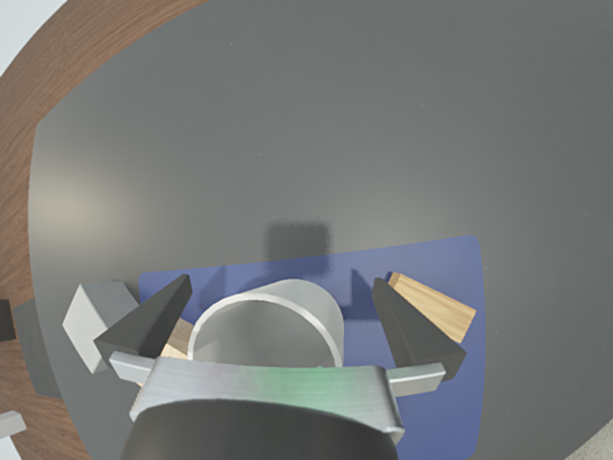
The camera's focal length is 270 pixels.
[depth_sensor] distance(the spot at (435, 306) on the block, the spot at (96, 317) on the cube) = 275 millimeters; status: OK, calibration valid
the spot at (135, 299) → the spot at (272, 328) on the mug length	154 millimeters.
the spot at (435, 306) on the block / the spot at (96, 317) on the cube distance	275 millimeters.
